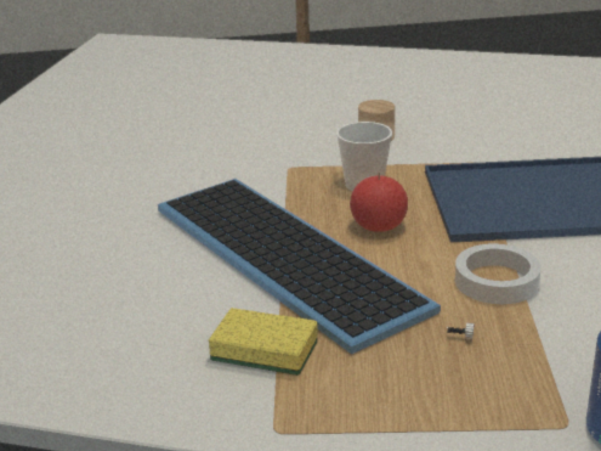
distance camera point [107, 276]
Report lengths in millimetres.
1228 millimetres
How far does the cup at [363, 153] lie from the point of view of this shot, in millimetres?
1366 millimetres
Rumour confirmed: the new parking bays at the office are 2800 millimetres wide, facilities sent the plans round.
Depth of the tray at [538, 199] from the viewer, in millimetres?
1362 millimetres
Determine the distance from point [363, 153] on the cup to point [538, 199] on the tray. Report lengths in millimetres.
251 millimetres
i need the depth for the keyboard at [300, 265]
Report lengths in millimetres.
1199 millimetres
